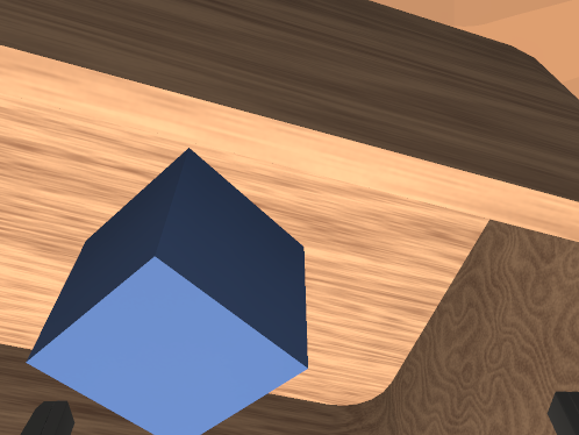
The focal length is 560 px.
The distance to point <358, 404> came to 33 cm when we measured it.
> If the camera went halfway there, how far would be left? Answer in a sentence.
Going by the figure you gave, it's 16.5 cm.
